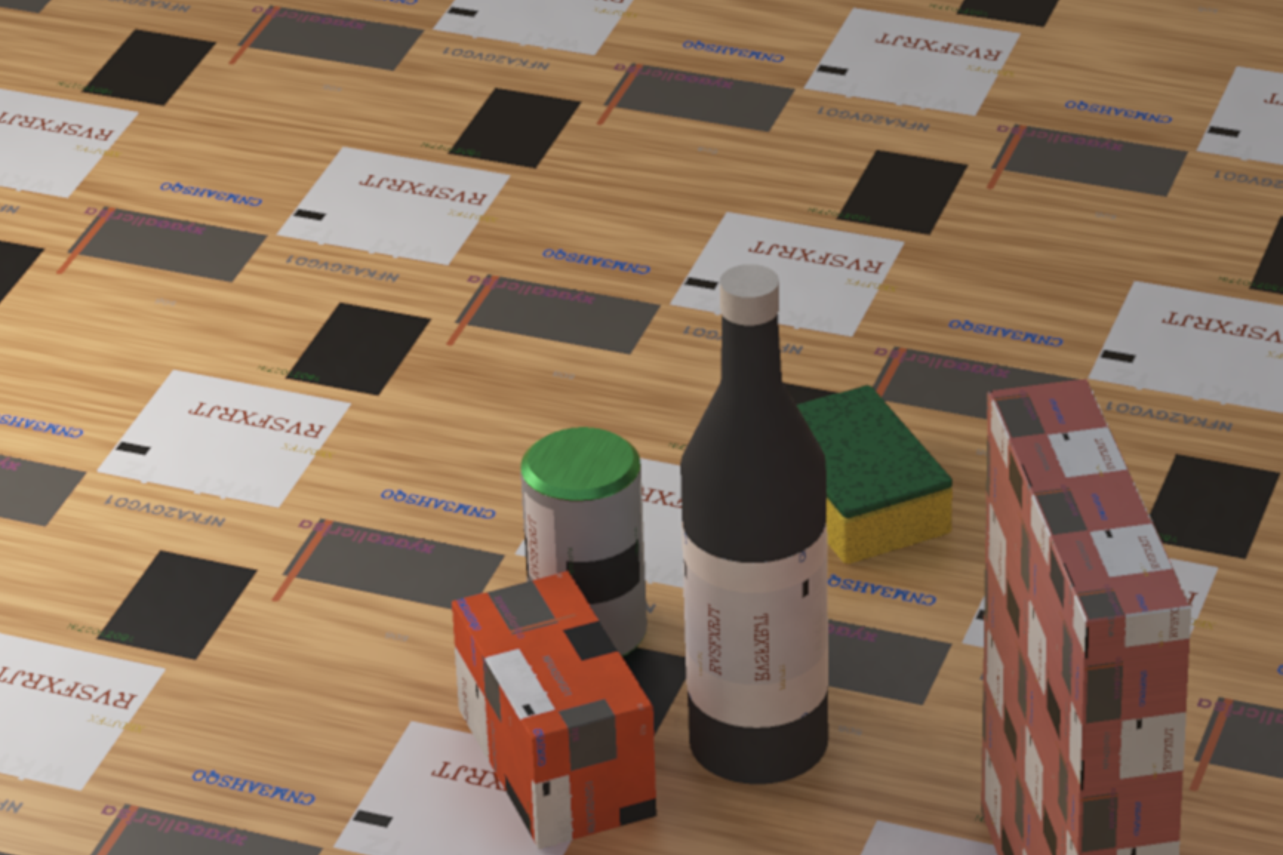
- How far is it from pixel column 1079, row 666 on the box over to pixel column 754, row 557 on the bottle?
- 0.27 meters.
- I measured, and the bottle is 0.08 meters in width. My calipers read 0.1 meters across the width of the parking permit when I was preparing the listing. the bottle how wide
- 0.08 meters.
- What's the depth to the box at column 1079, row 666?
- 2.23 meters.
